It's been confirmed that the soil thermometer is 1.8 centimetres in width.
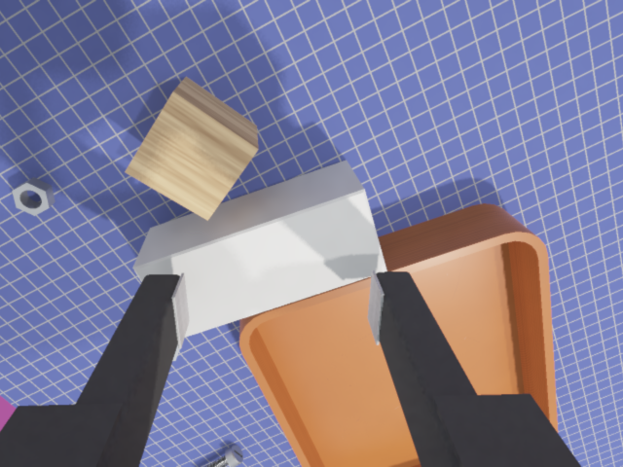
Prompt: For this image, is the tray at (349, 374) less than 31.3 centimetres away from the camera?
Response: Yep.

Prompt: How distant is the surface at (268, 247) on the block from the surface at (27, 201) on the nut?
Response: 10.5 centimetres.

